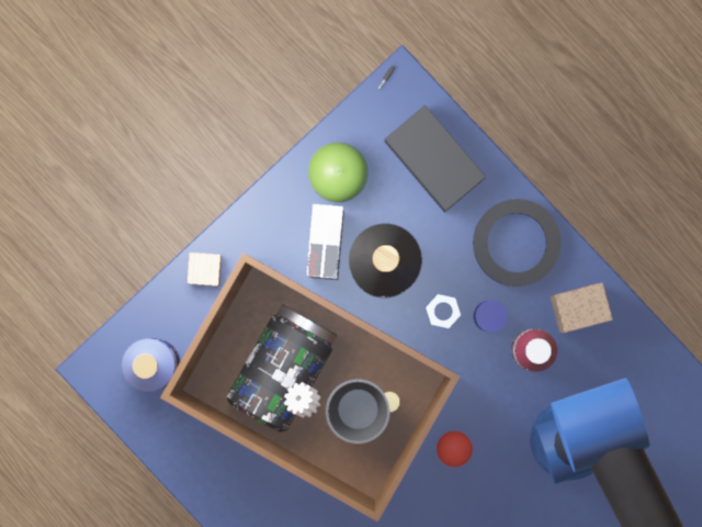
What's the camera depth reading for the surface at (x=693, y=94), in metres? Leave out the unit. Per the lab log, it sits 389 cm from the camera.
3.89
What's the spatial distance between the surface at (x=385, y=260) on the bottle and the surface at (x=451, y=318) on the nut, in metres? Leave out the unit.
0.31
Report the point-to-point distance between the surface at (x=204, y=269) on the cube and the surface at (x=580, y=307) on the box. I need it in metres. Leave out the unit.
0.48
